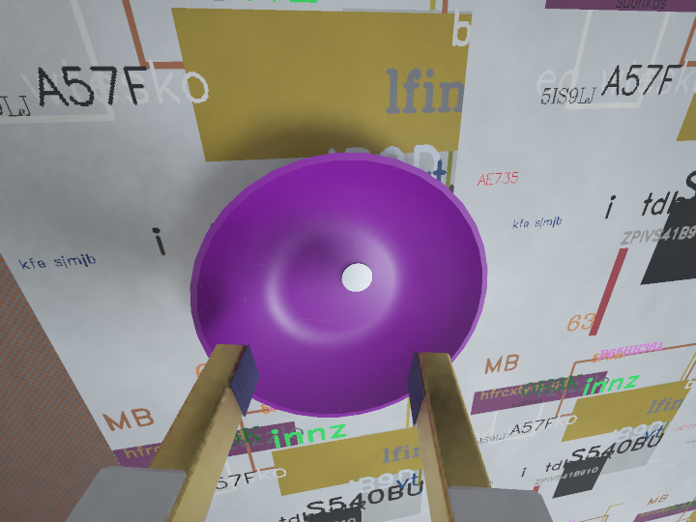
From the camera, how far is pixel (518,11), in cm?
About 13.1cm
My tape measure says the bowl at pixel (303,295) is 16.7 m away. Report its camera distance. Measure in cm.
Roughly 16.7cm. The 16.7 m figure must have the wrong number or unit.
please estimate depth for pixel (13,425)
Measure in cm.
About 99.4cm
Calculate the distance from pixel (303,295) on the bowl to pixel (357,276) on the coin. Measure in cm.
About 3.7cm
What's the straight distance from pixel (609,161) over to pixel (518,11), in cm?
About 11cm
